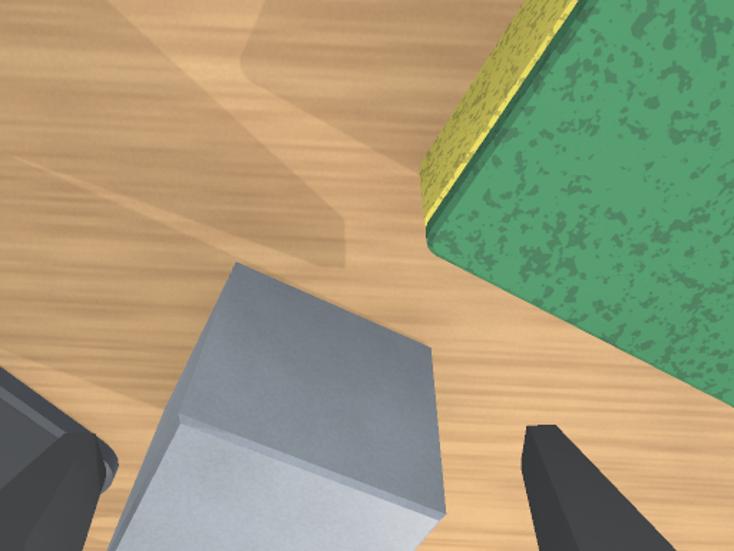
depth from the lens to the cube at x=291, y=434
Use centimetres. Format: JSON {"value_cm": 12.4}
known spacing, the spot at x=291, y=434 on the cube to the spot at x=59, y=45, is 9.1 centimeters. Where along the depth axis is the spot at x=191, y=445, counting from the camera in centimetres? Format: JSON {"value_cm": 11.8}
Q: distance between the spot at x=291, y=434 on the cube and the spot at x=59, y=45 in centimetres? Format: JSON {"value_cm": 9.1}
